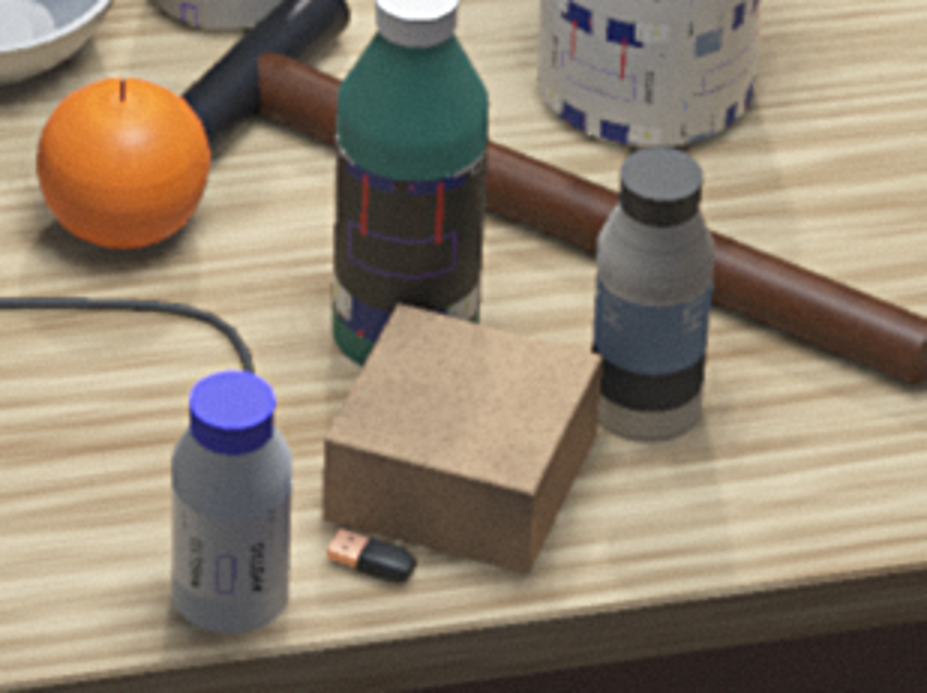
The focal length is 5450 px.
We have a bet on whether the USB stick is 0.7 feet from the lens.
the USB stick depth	6.4 feet
